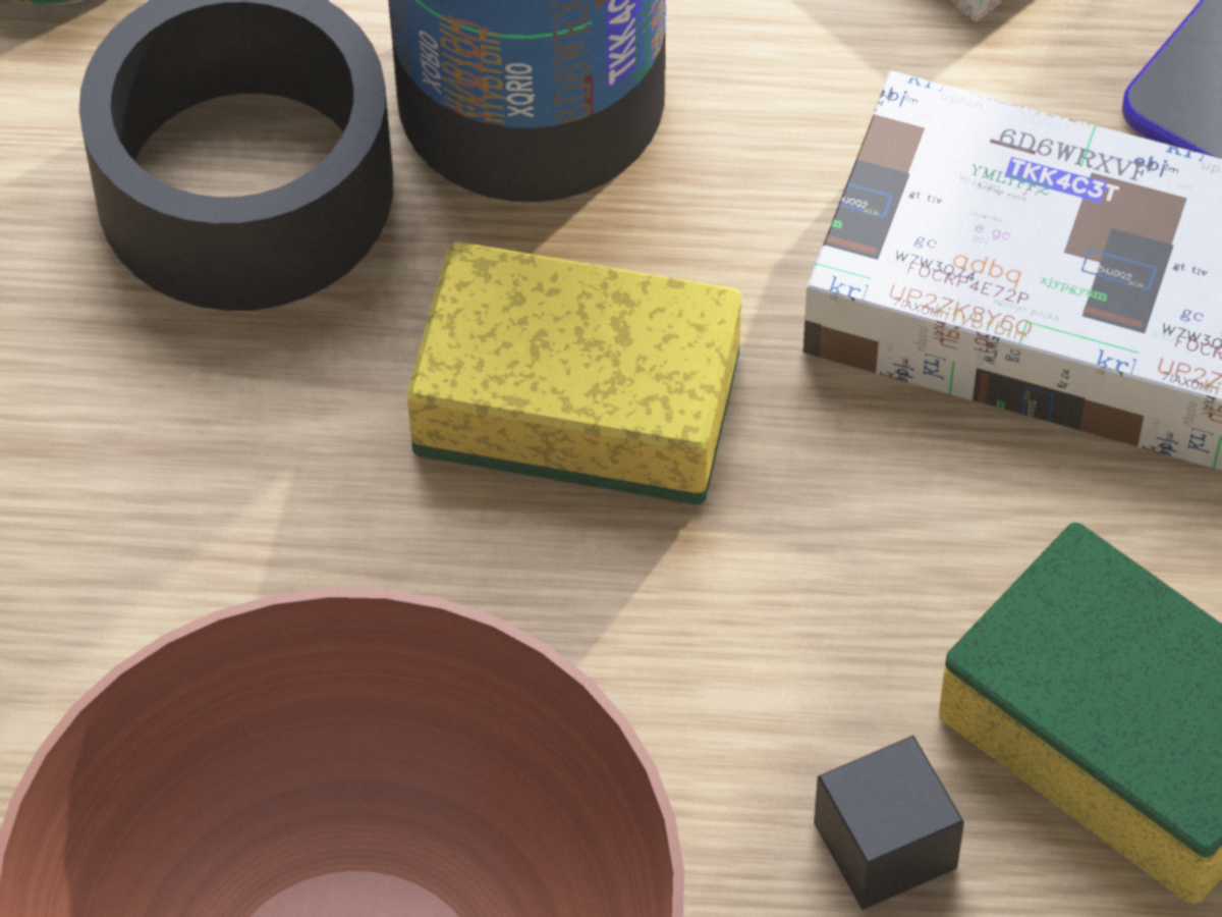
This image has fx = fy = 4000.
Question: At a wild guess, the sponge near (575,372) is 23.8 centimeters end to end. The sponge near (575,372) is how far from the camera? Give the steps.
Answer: Real size ≈ 9.5 cm
Opposite edges: (420, 345), (728, 399)
Apparent size = √((728 − 420)² + (399 − 345)²) = 313 px
Depth = focal length × real size ÷ apparent size = 4000 × 9.5 ÷ 313 = 121.4 cm
